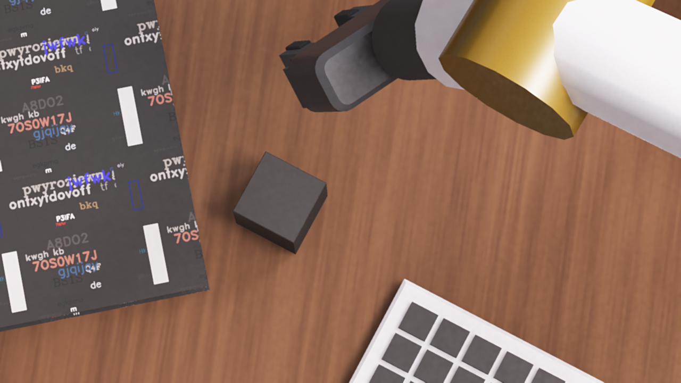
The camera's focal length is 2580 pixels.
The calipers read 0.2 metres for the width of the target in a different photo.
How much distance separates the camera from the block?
1.4 metres
